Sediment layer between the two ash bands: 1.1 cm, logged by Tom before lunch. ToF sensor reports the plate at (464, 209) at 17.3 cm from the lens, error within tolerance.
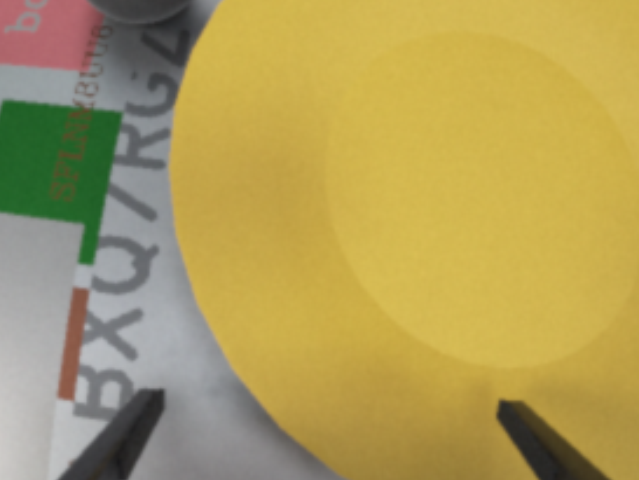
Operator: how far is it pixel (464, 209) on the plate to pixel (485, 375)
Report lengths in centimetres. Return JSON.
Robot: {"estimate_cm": 4.8}
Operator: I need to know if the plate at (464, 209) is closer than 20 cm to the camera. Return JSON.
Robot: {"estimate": true}
